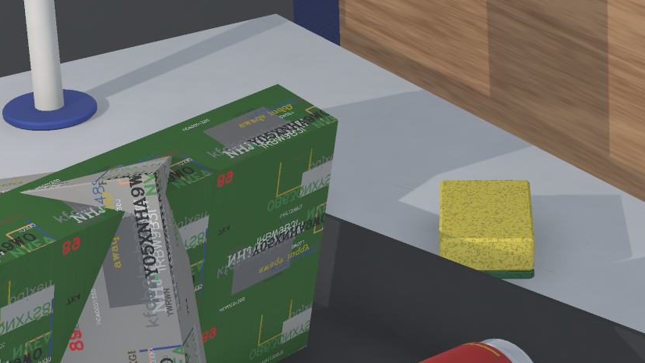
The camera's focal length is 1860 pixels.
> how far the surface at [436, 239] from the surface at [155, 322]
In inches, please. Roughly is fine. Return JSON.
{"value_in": 16}
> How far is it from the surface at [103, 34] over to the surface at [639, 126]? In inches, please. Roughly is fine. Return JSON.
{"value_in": 59}
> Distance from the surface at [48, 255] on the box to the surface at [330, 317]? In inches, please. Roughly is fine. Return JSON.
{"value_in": 13}
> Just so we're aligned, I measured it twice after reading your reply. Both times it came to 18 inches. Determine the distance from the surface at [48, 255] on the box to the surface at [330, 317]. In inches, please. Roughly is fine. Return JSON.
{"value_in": 18}
